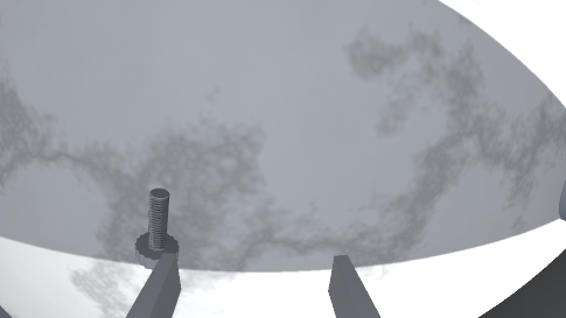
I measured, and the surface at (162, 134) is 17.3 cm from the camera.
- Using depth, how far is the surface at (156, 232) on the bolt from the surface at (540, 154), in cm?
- It comes to 32.8 cm.
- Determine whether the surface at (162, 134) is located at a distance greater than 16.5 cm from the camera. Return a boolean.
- True
